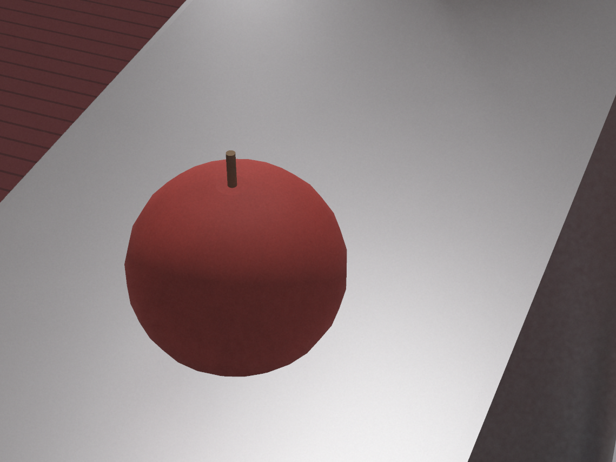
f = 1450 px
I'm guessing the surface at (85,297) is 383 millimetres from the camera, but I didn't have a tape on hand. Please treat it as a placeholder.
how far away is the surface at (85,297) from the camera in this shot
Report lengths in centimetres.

Around 42.7 centimetres

